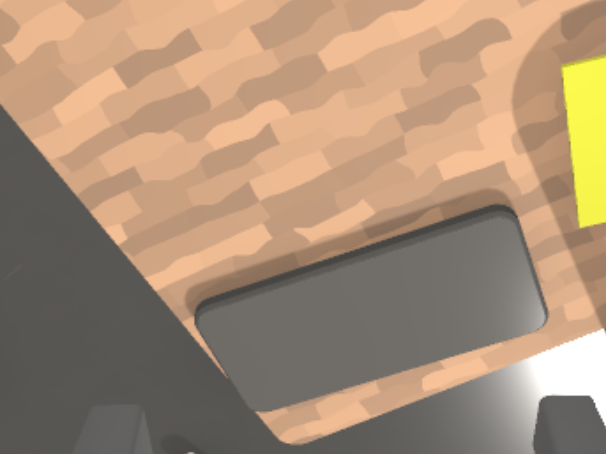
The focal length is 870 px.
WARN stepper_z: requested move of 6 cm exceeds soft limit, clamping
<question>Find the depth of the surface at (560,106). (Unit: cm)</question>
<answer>33.2</answer>
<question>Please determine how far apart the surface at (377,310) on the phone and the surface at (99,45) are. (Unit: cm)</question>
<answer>16</answer>
